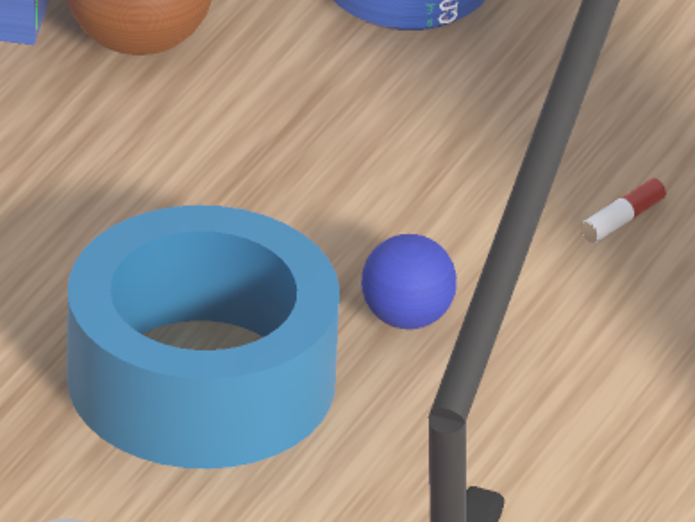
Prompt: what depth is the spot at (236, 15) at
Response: 7.8 feet

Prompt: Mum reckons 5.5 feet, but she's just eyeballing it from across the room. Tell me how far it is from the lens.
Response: 7.8 feet

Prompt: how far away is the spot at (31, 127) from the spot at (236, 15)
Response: 0.4 feet

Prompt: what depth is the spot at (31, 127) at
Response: 7.6 feet

